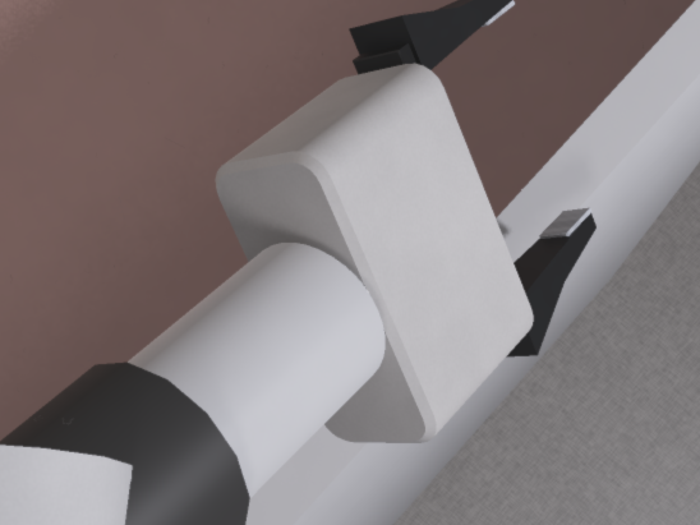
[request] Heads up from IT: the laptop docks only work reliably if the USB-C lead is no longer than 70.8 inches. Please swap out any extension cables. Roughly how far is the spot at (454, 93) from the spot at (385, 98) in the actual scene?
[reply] Approximately 18.8 inches
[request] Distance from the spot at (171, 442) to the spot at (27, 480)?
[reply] Approximately 1.8 inches
